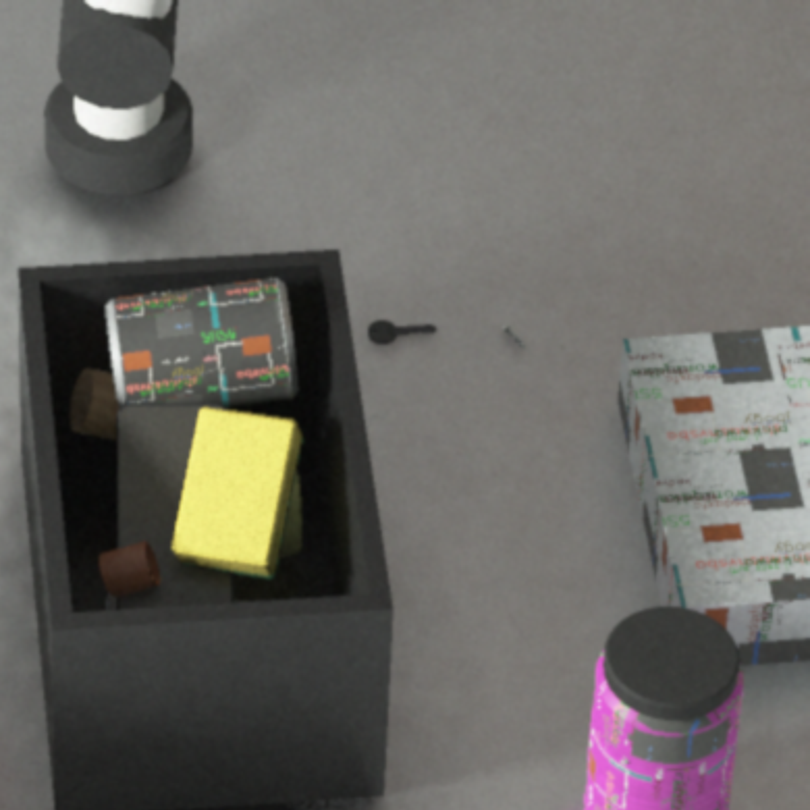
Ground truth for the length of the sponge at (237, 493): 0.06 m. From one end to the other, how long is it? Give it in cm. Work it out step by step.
Physical size = 6.0 cm, as given
So the length is 6.0 cm.
